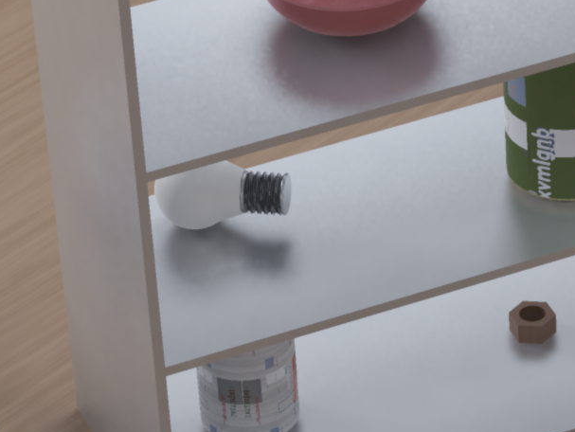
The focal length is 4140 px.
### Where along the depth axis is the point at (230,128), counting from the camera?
About 2.29 m.

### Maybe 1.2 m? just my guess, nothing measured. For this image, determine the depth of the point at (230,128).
2.29 m from the camera.

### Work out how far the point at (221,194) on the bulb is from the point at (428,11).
Approximately 0.16 m.

